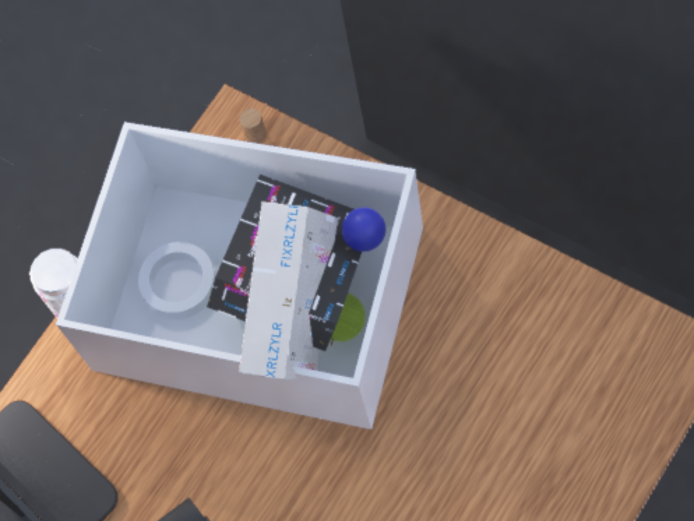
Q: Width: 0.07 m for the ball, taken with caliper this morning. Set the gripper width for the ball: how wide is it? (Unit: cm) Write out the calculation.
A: Physical span ≈ 7.0 cm (given)
So the width is 7.0 cm.
